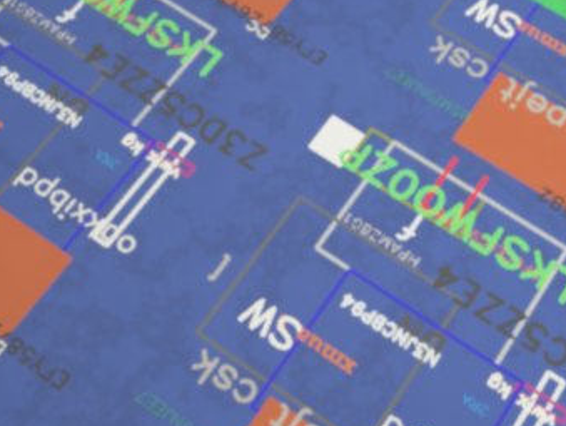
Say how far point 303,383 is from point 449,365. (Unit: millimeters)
That's roughly 73 millimetres.
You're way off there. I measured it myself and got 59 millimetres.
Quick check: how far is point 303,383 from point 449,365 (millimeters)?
It's 59 millimetres.
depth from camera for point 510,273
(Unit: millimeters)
Depth: 354 millimetres.
